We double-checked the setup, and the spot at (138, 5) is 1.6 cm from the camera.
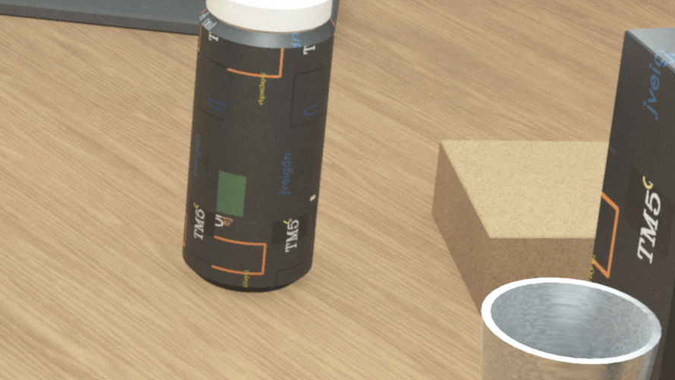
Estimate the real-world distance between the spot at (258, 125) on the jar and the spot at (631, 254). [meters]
0.21 m.
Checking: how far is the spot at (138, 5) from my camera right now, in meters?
About 1.562 m, going by the photo. Is 1.6 cm a typo?
